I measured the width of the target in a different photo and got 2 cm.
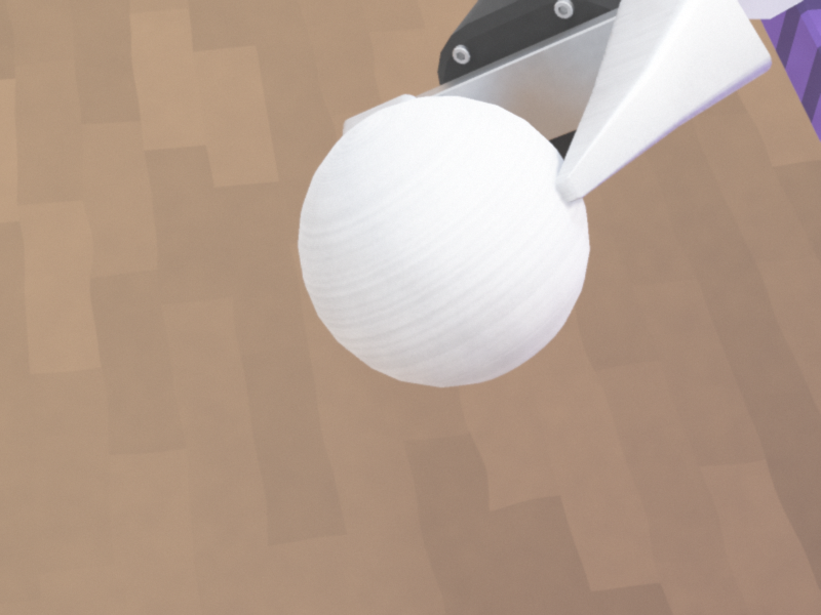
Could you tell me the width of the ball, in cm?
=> approx. 6.1 cm
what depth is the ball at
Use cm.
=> approx. 36 cm
